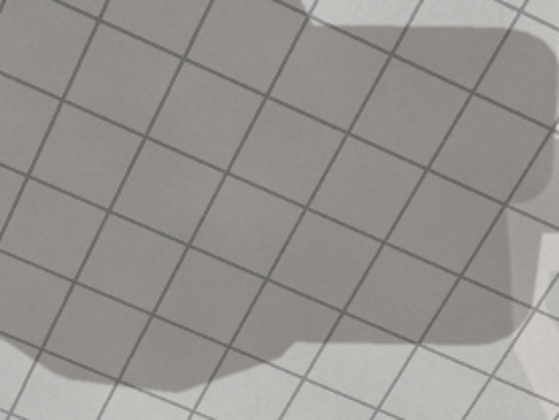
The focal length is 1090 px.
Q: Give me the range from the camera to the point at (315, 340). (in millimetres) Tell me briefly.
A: Approximately 190 mm.
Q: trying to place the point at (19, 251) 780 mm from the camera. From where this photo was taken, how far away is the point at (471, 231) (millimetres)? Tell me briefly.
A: Depth: 184 mm.
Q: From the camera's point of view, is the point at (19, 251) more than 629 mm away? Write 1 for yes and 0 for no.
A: 0
